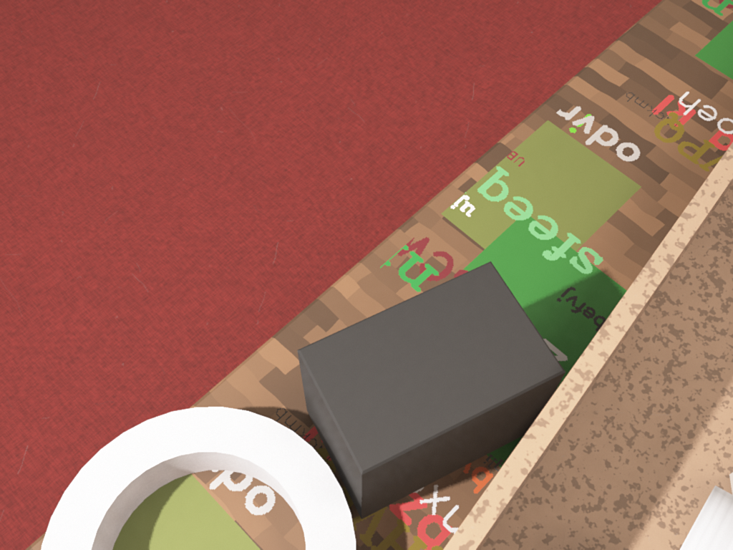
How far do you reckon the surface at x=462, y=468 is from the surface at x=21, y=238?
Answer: 947 mm
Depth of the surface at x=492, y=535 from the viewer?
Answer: 322 mm
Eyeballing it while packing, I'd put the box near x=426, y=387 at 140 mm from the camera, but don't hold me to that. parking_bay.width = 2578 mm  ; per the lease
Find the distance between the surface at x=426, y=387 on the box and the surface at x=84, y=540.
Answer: 133 mm
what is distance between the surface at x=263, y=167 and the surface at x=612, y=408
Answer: 902 mm
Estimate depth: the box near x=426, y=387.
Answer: 287 mm
